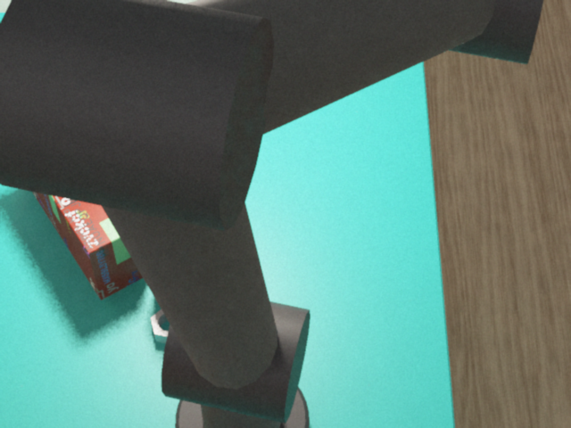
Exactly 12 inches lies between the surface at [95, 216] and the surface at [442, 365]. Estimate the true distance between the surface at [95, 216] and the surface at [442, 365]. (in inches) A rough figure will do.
12 inches
